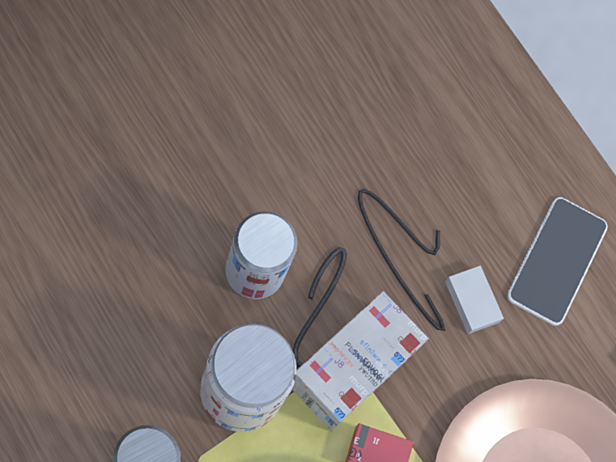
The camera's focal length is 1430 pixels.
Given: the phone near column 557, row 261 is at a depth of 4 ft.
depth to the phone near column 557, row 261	4 ft.
